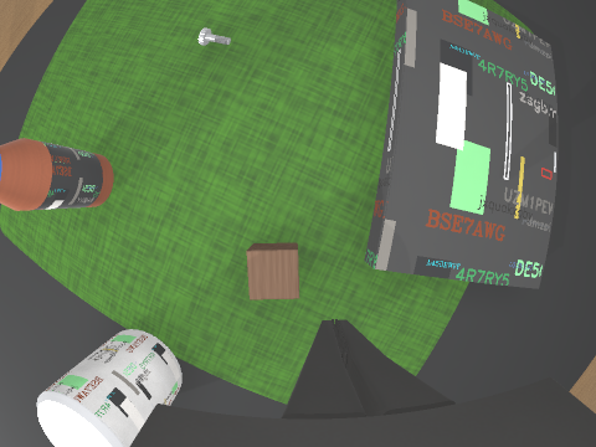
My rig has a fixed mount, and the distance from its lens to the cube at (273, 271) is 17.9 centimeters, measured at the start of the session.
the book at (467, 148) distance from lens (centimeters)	17.9
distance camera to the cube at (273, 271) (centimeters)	17.9
